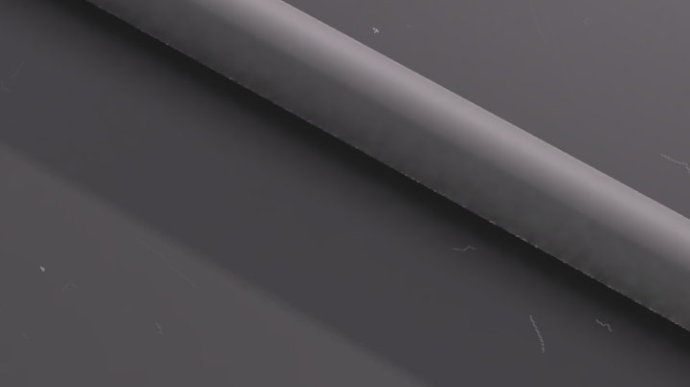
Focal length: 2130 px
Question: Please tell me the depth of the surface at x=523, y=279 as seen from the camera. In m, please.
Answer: 0.552 meters

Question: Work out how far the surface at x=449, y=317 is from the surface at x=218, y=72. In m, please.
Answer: 0.091 meters

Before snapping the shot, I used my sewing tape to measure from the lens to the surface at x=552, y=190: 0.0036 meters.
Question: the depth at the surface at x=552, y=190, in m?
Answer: I think there's been a mix-up: it looks like 0.534 meters, not 0.0036 meters.

